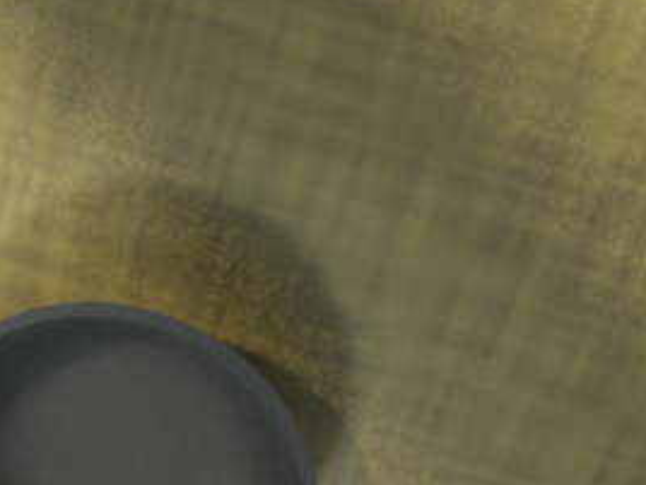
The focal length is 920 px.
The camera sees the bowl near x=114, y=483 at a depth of 0.22 m.
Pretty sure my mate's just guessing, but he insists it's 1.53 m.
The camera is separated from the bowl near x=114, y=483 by 0.22 m.
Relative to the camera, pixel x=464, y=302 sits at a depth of 0.2 m.
